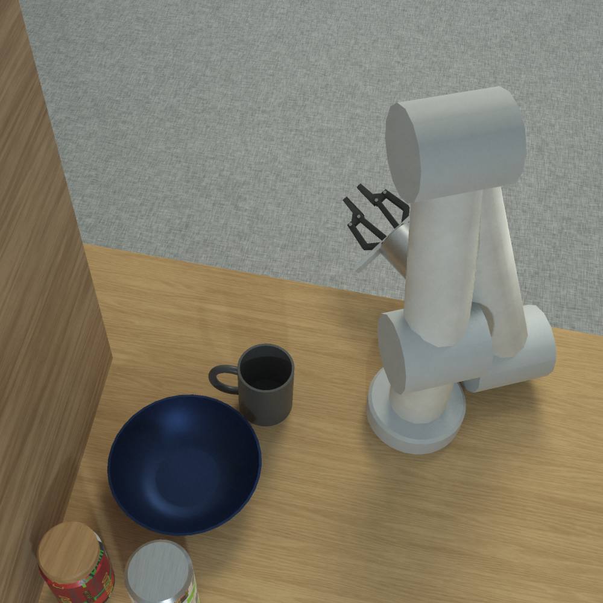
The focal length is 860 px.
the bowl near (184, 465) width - 17.4 cm
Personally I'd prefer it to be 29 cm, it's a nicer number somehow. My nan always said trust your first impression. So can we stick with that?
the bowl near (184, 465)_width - 17.4 cm
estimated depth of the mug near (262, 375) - 108.5 cm
